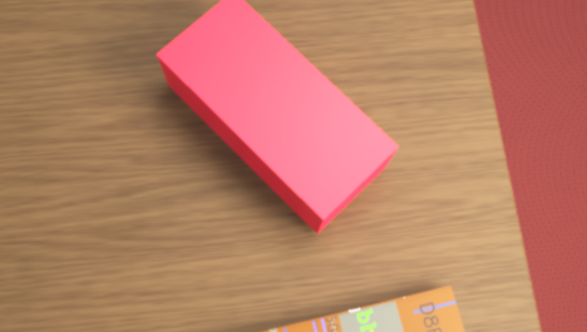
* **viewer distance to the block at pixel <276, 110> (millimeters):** 316
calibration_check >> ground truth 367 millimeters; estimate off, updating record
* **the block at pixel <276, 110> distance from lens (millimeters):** 367
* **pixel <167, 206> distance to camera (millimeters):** 394
